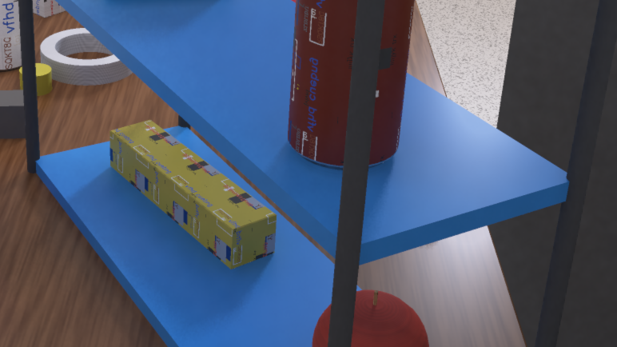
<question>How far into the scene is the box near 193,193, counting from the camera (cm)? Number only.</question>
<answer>90.8</answer>
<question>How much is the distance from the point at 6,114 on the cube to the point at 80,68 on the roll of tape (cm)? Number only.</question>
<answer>14</answer>
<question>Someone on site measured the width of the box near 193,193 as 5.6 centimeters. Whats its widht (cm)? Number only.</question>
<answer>5.6</answer>
